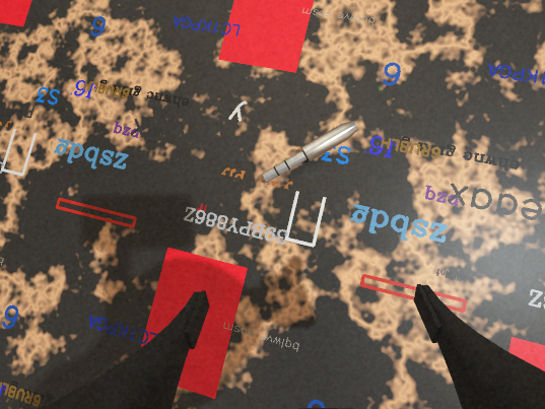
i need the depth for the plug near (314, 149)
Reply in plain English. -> I'd estimate 0.175 metres.
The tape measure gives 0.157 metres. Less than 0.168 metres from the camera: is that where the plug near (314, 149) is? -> Yes.
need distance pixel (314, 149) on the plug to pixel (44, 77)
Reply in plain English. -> Straight line: 0.184 metres.
